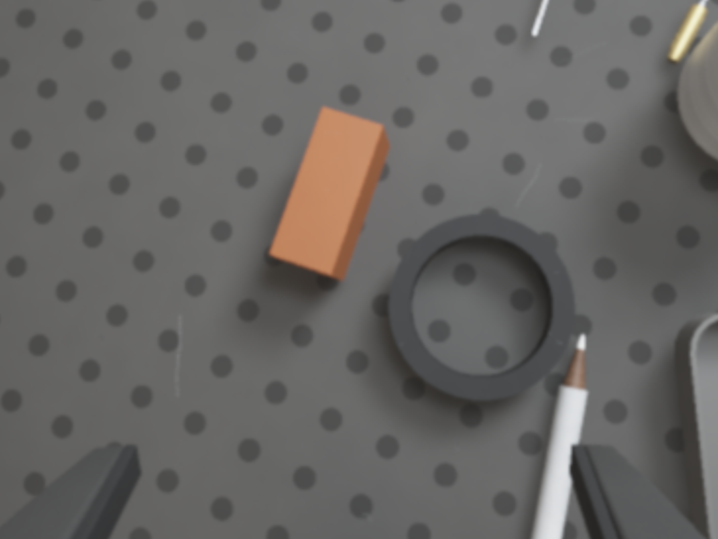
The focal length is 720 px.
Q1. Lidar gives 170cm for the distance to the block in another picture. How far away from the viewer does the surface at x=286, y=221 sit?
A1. ~37.7cm

